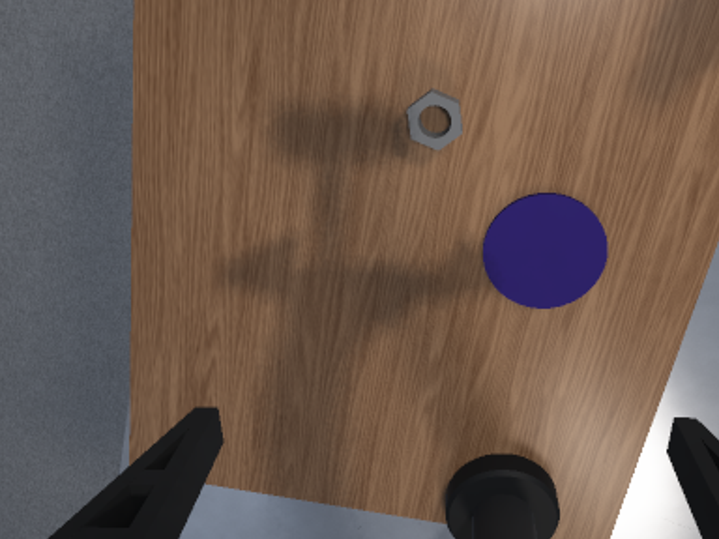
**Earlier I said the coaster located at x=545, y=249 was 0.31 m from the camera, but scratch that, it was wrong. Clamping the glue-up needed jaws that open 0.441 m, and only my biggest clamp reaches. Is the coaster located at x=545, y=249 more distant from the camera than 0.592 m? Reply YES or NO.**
NO

